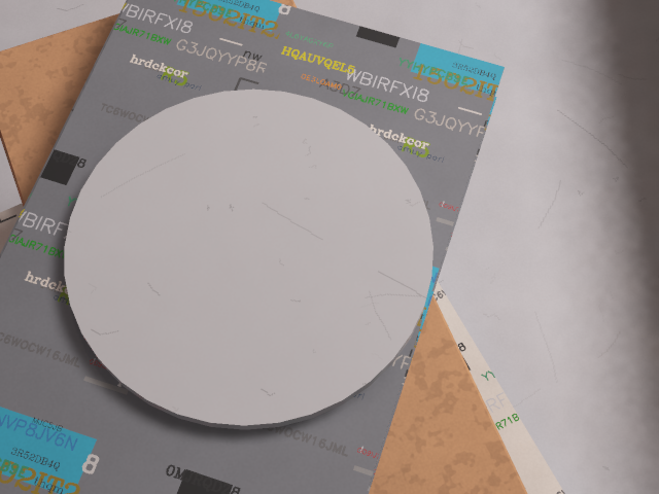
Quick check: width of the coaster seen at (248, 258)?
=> I'd say 100 millimetres.
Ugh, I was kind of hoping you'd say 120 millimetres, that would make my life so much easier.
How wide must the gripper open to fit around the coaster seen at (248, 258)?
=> About 100 millimetres across.
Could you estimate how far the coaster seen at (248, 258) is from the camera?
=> Its depth is about 324 millimetres.
